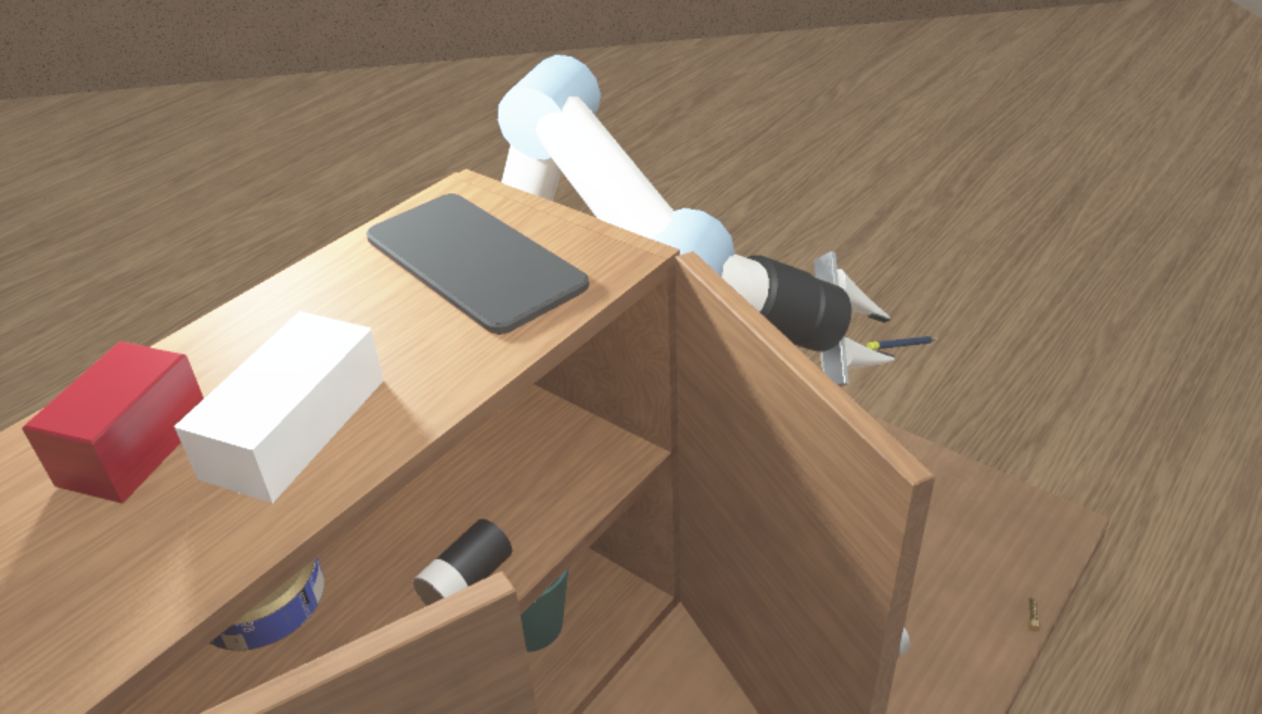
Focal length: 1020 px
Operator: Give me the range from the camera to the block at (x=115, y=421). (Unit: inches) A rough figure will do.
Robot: Roughly 20 in
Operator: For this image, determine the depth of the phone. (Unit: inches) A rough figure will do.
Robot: Roughly 26 in
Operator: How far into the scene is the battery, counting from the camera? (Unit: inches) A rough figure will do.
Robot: Roughly 26 in
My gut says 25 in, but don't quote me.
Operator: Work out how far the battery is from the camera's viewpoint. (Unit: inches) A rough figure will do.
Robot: Roughly 26 in
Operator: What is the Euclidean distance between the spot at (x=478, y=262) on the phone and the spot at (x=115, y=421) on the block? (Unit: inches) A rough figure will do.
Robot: Roughly 9 in
